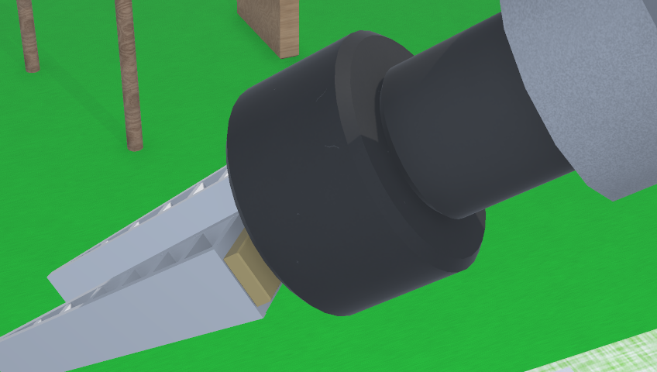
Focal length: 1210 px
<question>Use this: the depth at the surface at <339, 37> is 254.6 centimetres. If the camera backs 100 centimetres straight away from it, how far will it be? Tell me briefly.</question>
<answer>That would be 354.6 centimetres.</answer>
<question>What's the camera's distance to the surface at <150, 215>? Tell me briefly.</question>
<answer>46.4 centimetres from the camera.</answer>
